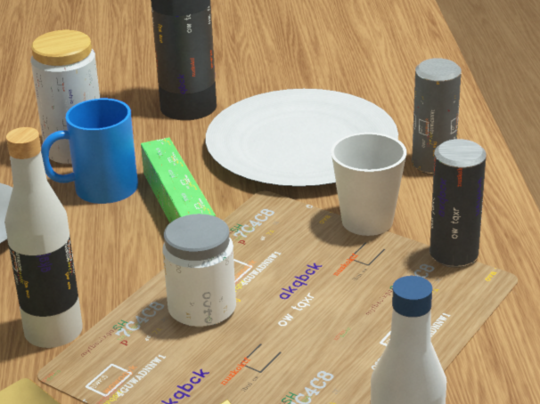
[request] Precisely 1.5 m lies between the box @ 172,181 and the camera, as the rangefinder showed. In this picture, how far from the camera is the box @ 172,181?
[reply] 1.5 m
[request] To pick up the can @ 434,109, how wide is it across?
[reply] about 0.05 m
